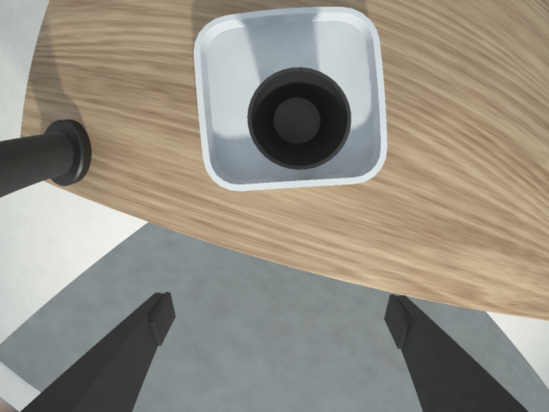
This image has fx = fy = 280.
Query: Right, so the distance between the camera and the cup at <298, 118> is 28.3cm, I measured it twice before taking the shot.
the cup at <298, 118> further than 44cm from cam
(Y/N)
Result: N
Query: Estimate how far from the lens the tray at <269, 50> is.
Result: The depth is 26.8cm.
